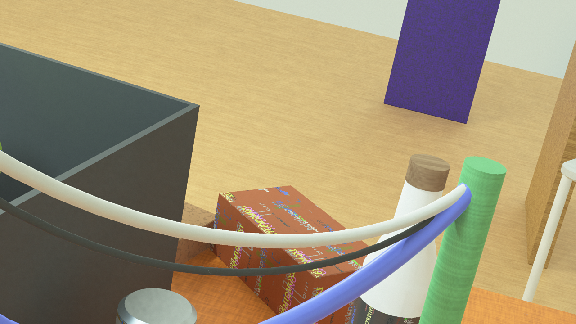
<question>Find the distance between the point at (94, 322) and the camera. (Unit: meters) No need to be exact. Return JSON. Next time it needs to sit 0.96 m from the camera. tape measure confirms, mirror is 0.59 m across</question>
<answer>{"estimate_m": 0.68}</answer>
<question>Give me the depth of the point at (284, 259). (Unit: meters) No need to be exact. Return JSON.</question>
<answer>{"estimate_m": 0.87}</answer>
